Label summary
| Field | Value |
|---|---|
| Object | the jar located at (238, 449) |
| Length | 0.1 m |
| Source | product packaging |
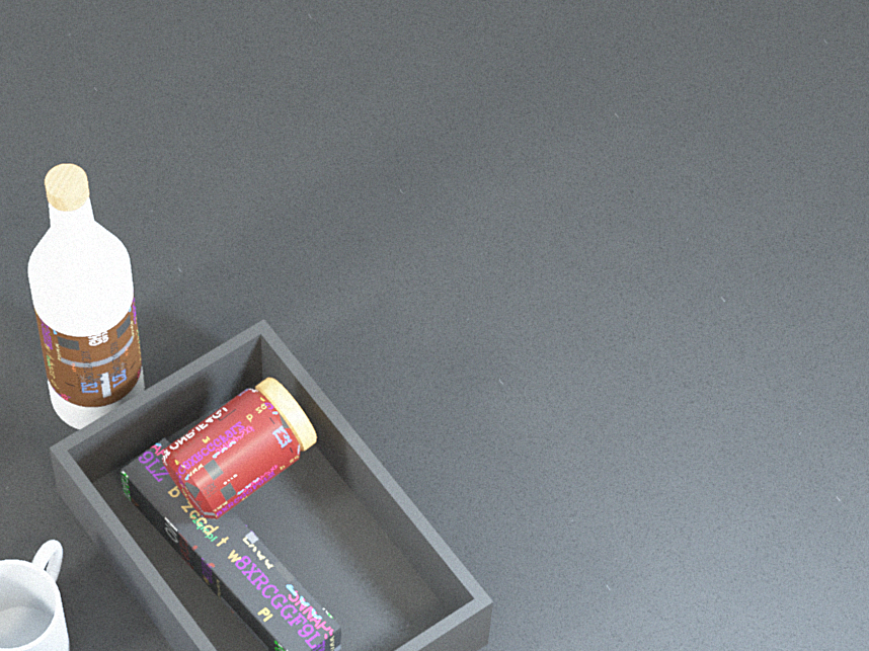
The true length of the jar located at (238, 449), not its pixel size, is 0.1 m.
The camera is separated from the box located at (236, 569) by 1.9 m.
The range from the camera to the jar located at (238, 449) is 1.9 m.
